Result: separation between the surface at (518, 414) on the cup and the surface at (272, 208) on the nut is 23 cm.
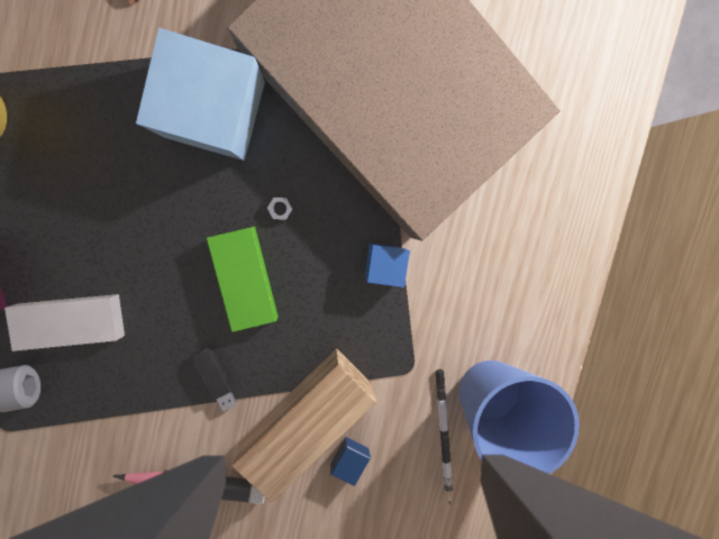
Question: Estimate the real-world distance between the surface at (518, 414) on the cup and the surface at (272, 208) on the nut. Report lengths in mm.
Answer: 230 mm.

